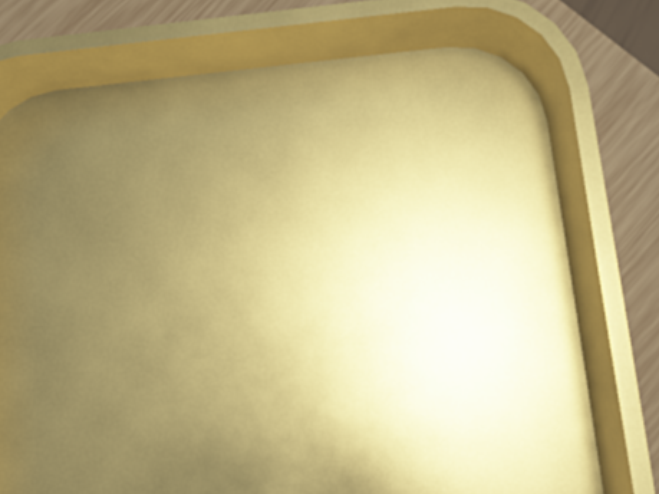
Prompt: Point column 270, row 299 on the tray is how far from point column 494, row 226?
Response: About 0.078 m

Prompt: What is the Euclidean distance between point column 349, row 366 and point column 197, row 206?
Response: About 0.075 m

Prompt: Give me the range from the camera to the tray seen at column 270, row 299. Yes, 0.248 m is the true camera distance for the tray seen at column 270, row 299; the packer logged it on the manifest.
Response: 0.248 m

